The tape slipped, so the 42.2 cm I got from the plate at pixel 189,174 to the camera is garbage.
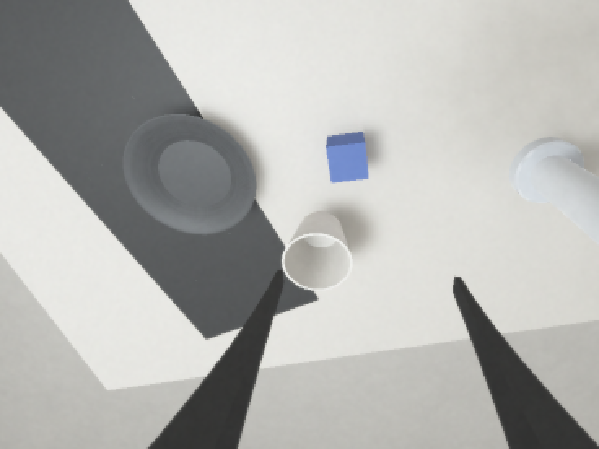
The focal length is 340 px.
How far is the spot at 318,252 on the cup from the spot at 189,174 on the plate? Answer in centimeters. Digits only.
21.4
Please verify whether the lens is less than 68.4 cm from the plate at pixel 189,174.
Yep.
